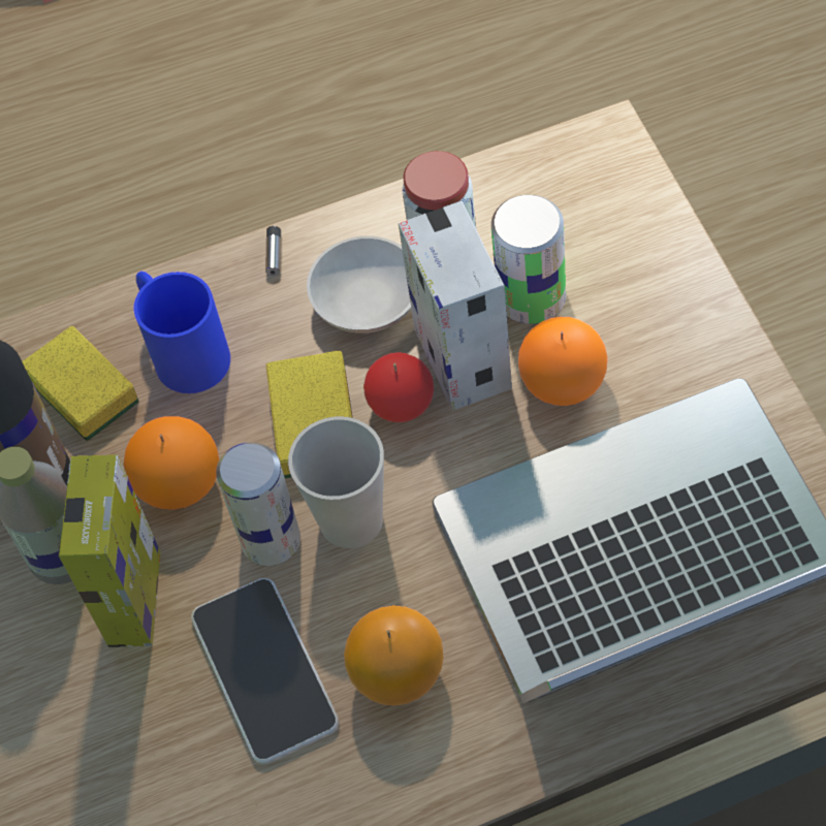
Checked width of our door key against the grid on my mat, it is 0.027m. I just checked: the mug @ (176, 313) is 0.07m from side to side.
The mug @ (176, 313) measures 0.07m across.
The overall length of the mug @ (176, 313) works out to 0.11m.
